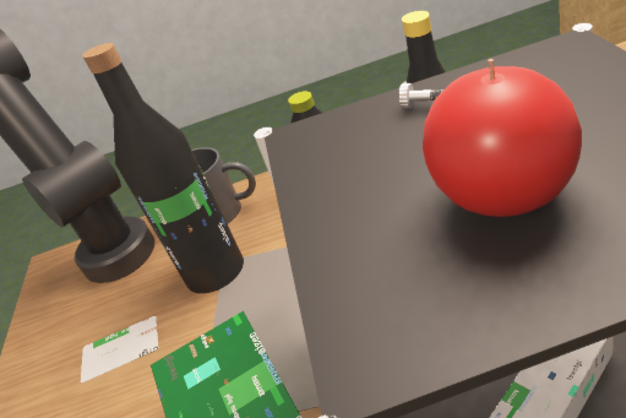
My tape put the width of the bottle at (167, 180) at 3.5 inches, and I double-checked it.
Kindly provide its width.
3.5 inches
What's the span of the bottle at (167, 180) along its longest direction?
14.6 inches
